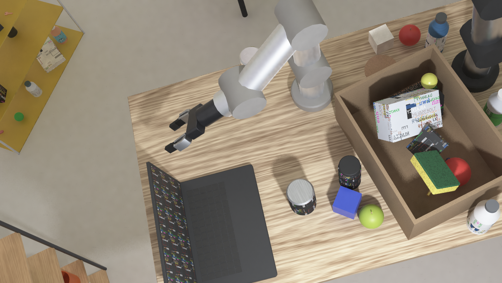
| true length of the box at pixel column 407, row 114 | 0.17 m |
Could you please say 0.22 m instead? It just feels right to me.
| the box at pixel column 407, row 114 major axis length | 0.17 m |
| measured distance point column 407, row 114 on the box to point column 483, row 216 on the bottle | 0.31 m |
